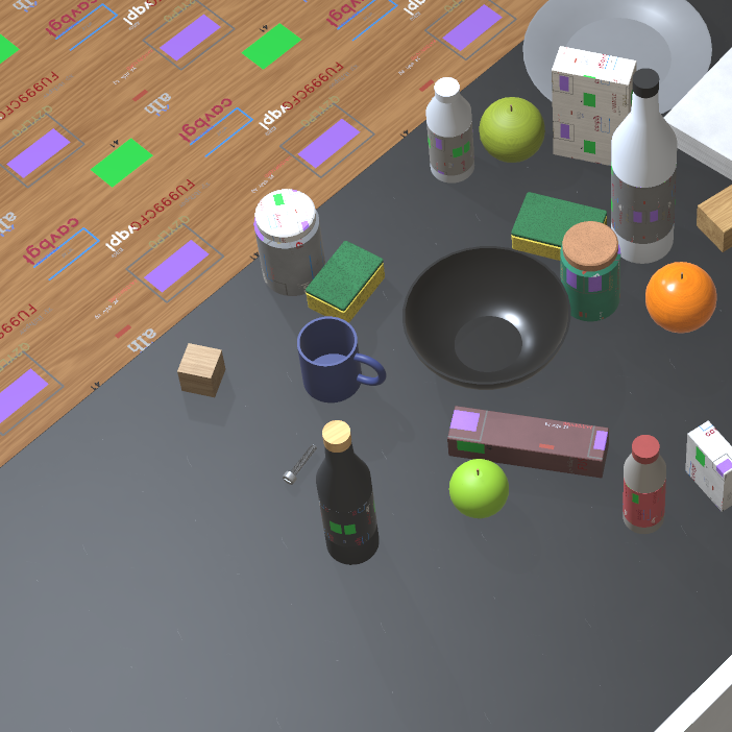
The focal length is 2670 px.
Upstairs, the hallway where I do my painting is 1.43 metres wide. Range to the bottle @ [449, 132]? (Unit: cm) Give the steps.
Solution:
Actual size ≈ 5.3 cm
Endpoints: (428, 131), (472, 128)
Apparent size = √((472 − 428)² + (131 − 128)²) = 44 px
Depth = focal length × actual size / apparent size = 2670 × 5.3 / 44 = 321.6 cm
